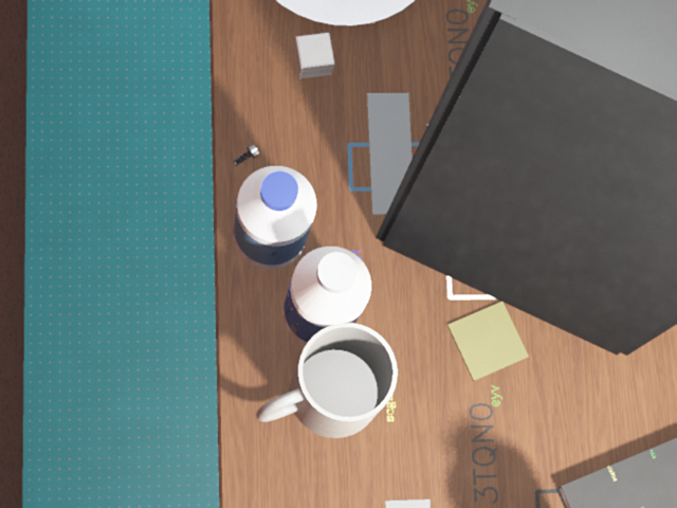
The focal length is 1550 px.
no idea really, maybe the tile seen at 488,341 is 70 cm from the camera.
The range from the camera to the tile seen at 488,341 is 135 cm.
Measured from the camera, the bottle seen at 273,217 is 124 cm away.
